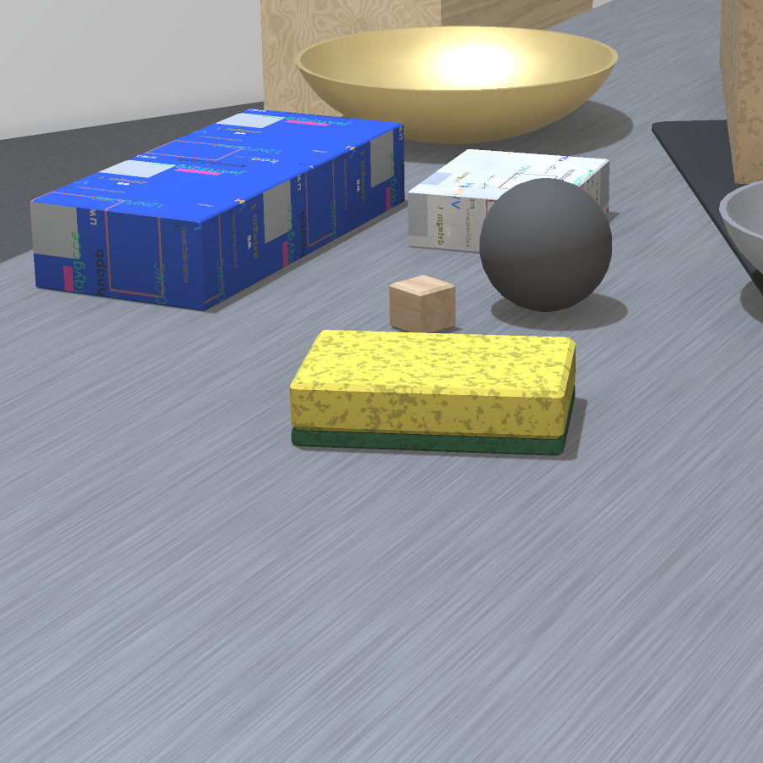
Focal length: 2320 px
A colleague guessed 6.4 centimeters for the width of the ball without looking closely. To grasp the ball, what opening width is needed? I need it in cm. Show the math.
Distance from the camera: about 97.4 cm
Edge pixels: (480, 245), (611, 245)
Span in pixels = 611 - 480 = 131 px
Actual span = distance from the camera * span in pixels / focal length = 97.4 * 131 / 2320 = 5.5 cm
